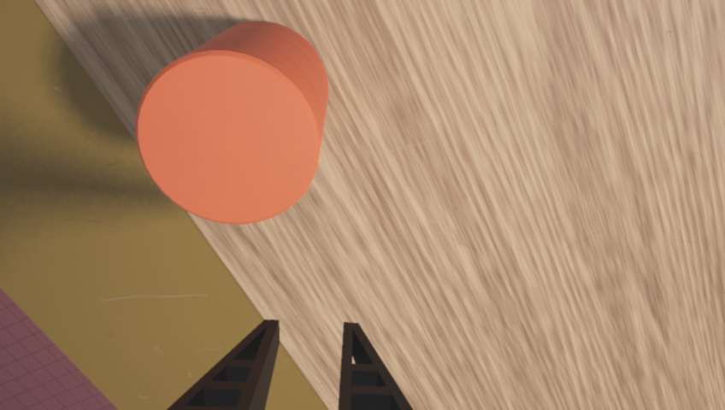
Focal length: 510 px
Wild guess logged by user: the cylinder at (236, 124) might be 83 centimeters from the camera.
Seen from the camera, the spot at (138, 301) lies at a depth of 23 centimeters.
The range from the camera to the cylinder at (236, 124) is 13 centimeters.
